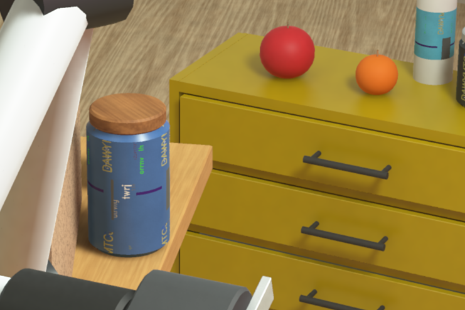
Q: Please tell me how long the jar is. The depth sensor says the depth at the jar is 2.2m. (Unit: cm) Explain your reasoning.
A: Distance ≈ 220.0 cm (as stated)
Edge pixels: (128, 93), (128, 256)
Span in the image = 256 - 93 = 163 px
Focal length ≈ 2050 px
Real span = distance × span in the image / focal length = 220.0 × 163 / 2050 = 17.5 cm
